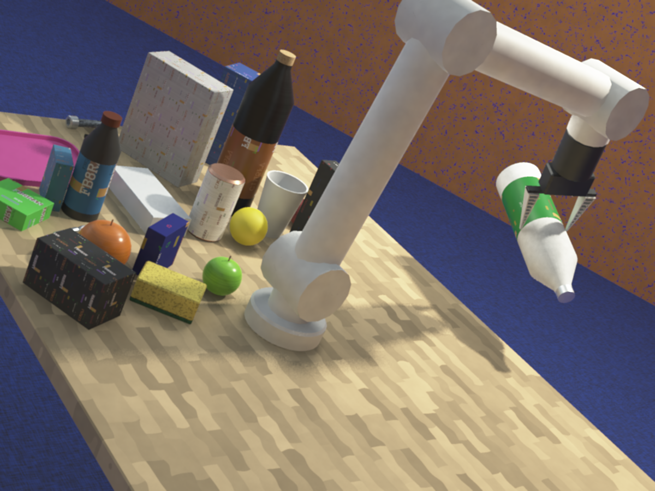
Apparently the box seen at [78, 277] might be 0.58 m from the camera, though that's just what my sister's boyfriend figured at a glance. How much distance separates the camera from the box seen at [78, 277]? Around 1.29 m.
